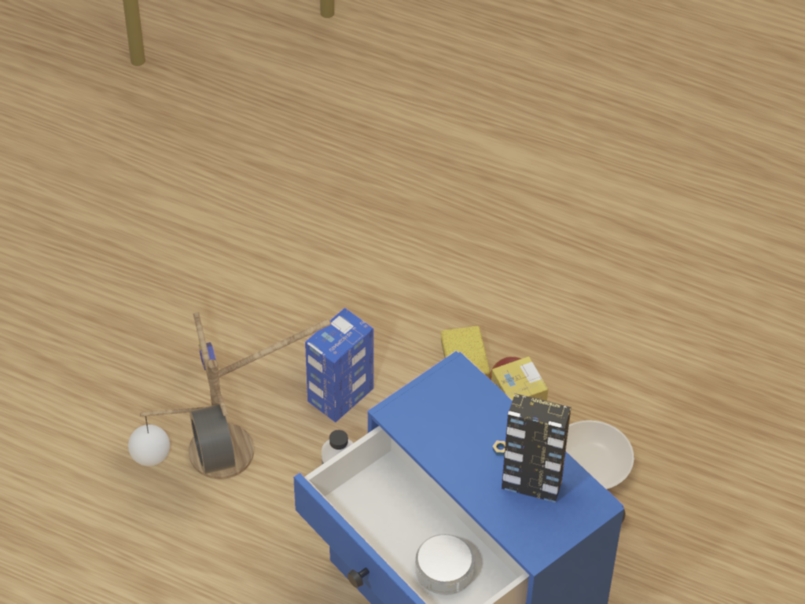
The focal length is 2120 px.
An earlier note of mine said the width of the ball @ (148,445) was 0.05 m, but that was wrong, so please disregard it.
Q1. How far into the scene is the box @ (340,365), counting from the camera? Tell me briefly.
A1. It's 3.41 m away.

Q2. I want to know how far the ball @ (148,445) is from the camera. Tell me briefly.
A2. Estimated at 3.37 m.

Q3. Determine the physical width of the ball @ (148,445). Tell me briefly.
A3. About 0.06 m.

